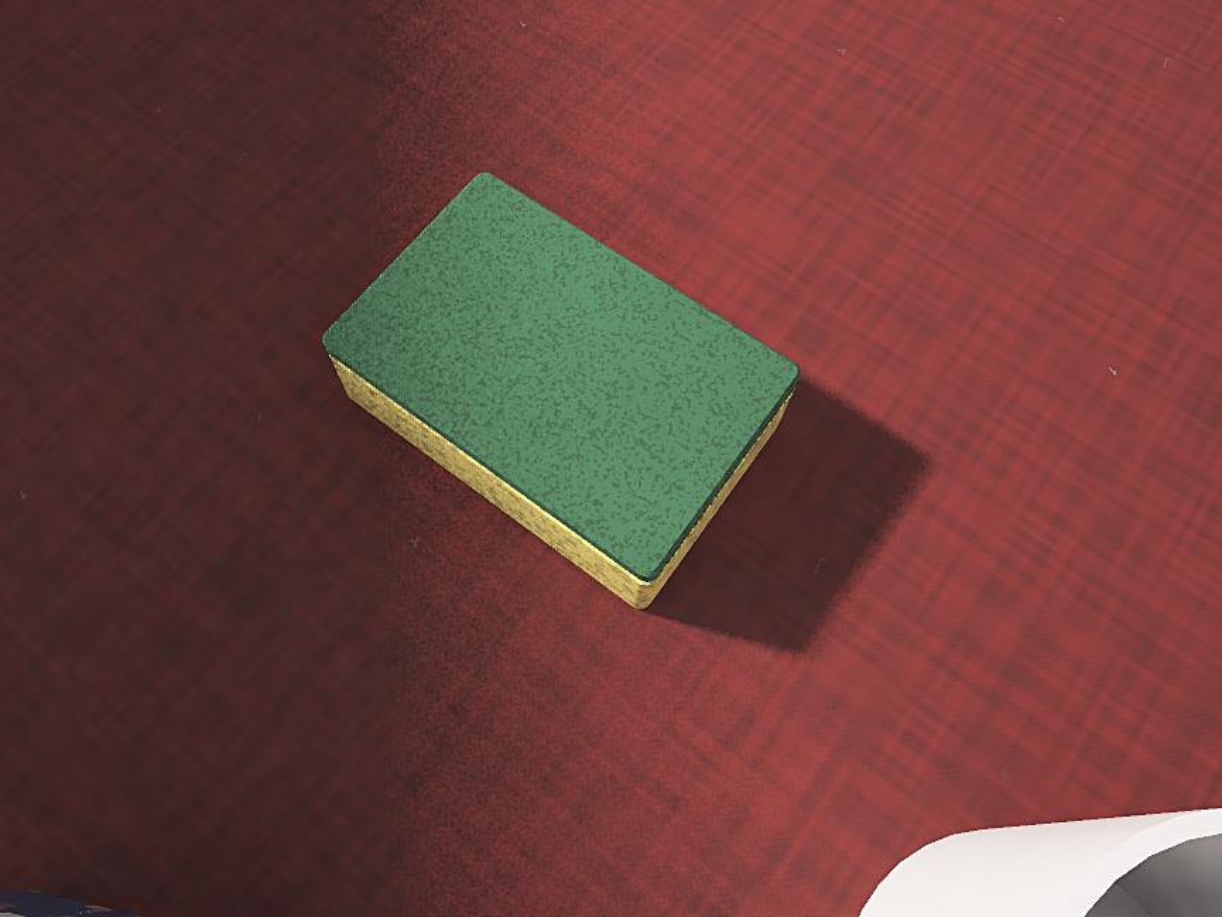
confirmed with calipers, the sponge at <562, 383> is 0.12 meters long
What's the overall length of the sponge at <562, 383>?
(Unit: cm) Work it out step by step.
Actual size ≈ 12.0 cm (from the question)
So the length is 12.0 cm.
